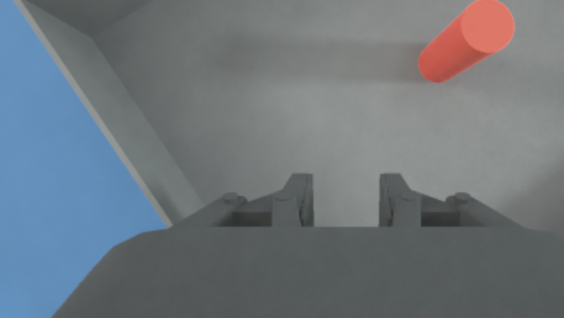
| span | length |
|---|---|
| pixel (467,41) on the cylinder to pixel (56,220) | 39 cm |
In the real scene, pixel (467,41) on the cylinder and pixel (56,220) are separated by 39 cm, point to point.
